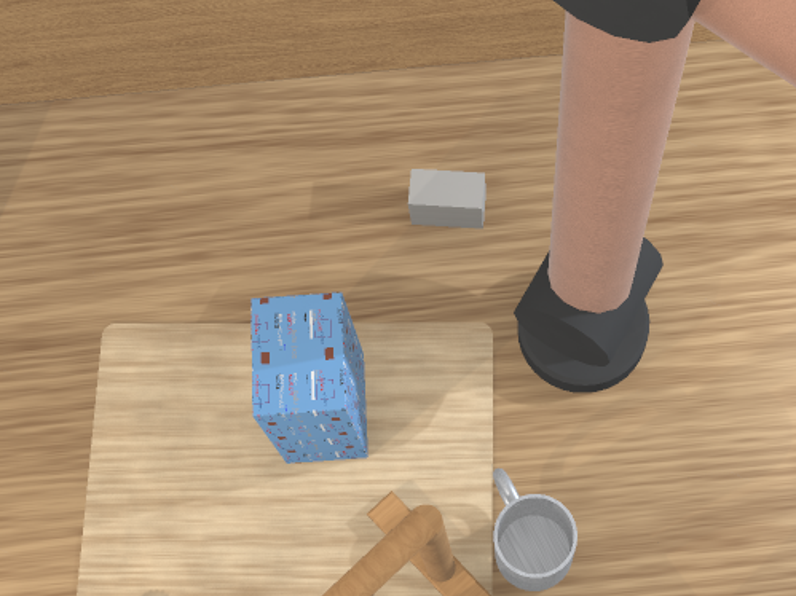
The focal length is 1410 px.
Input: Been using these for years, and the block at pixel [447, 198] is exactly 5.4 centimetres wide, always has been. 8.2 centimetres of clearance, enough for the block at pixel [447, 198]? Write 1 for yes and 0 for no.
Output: 1
